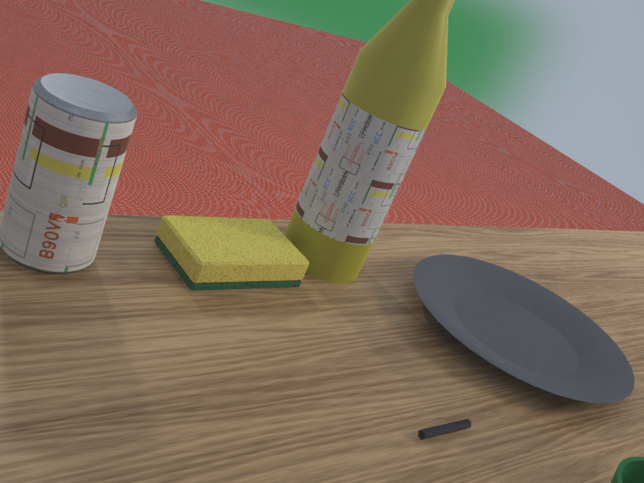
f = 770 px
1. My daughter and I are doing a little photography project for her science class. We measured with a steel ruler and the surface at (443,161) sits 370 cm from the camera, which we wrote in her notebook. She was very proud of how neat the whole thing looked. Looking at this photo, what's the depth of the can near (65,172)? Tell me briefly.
42.9 cm from the camera.
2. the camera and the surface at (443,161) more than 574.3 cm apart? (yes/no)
no
